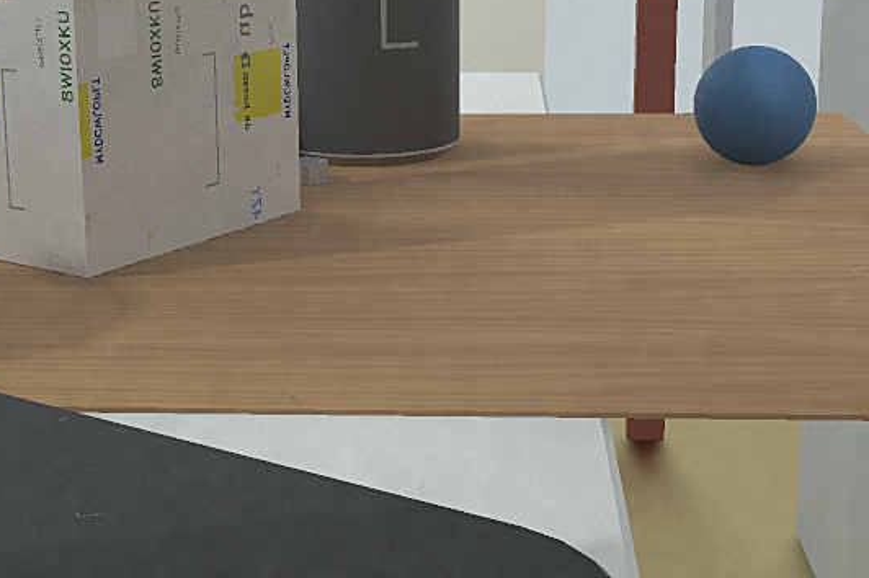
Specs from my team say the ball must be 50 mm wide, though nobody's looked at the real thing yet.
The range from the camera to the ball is 507 mm.
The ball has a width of 39 mm.
